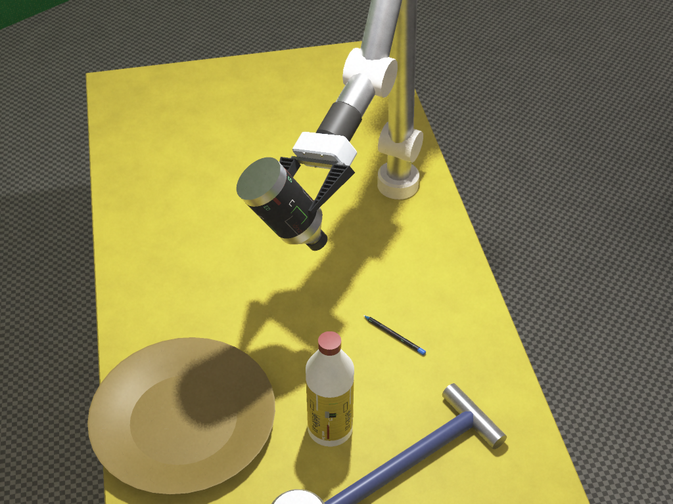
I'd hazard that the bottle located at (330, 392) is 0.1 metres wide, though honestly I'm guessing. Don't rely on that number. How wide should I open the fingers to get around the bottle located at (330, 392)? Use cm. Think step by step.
Distance from the camera ≈ 129.9 cm
Edge pixels: (306, 388), (353, 388)
Size in pixels = 353 - 306 = 47 px
Focal length ≈ 970 px
Physical size = distance from the camera × size in pixels / focal length = 129.9 × 47 / 970 = 6.3 cm
